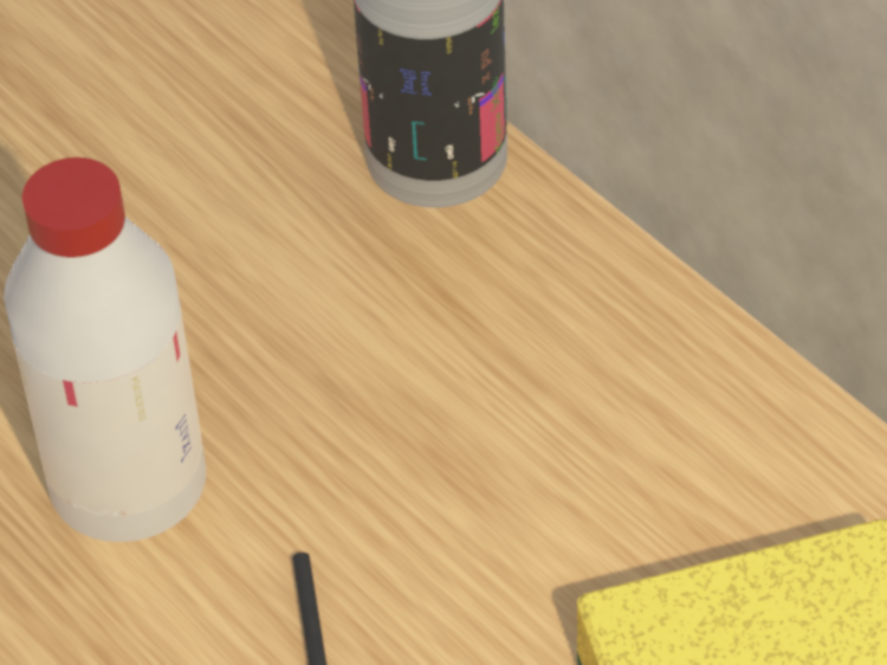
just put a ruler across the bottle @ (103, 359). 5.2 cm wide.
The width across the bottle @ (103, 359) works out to 5.2 cm.
